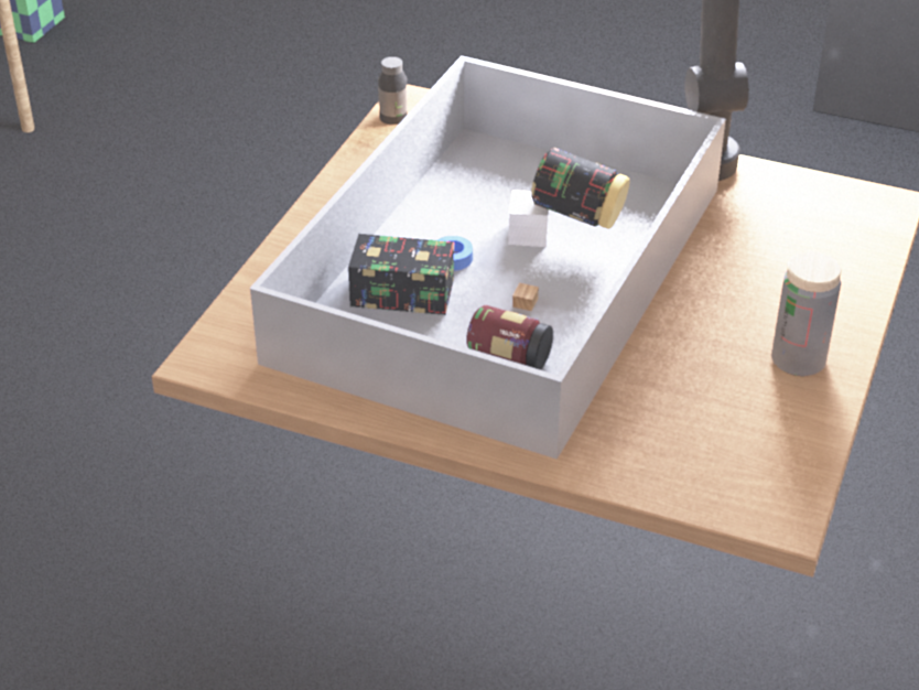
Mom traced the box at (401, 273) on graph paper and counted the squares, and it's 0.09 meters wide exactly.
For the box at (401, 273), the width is 0.09 meters.
